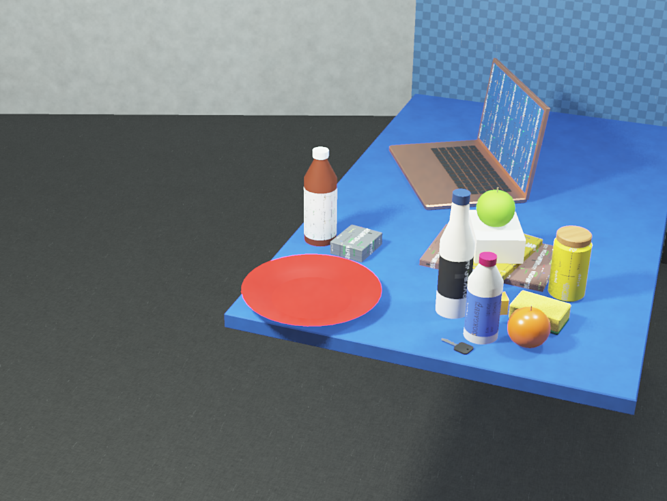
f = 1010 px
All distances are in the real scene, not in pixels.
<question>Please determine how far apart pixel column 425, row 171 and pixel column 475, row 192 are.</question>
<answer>0.15m</answer>
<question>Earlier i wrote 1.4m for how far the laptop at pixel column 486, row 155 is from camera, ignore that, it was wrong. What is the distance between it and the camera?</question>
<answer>2.39m</answer>
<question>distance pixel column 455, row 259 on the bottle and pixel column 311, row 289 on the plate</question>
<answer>0.29m</answer>
